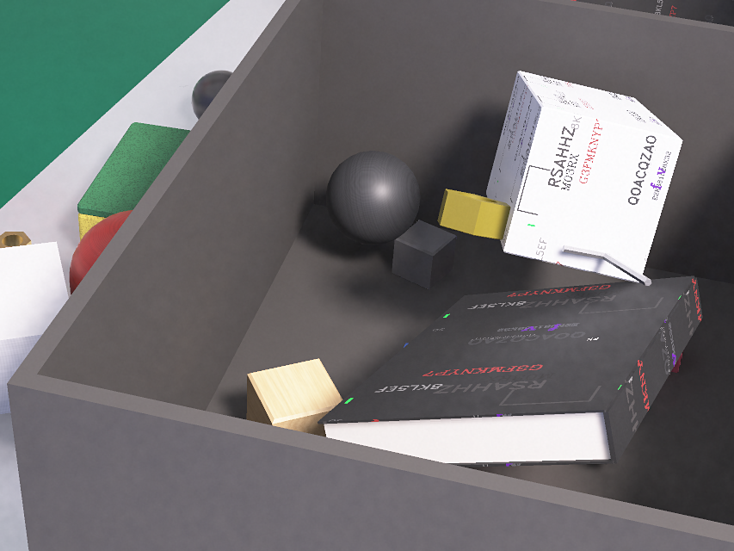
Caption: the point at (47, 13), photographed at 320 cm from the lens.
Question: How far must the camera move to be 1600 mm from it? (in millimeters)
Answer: 1600 mm

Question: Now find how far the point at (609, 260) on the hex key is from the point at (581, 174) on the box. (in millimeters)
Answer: around 48 mm

